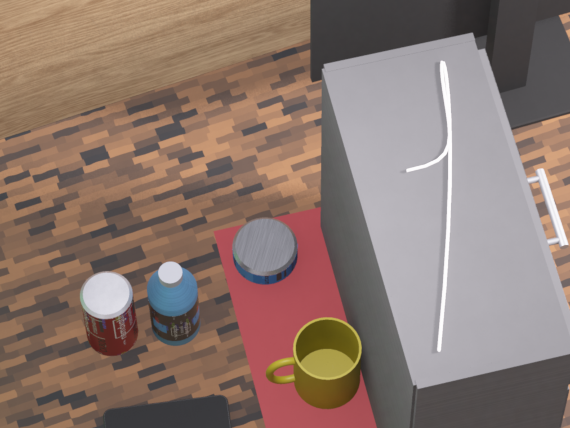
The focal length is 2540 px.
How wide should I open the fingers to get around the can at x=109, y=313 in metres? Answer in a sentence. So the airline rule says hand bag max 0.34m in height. I'd put it at 0.07m.
